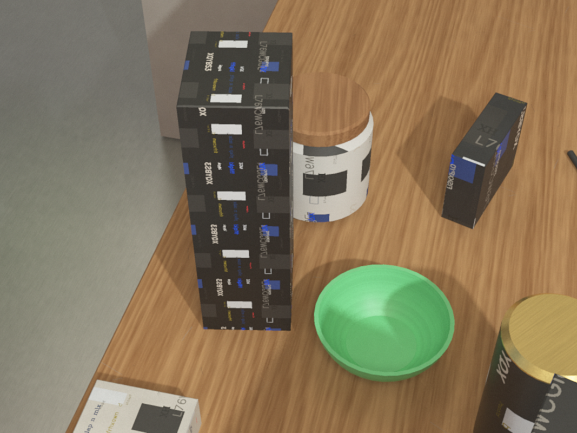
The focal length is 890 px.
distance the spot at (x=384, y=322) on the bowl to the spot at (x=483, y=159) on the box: 148 mm
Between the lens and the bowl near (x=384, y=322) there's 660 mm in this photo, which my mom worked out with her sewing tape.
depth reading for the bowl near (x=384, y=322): 660 mm
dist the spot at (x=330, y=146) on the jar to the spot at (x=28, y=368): 1106 mm
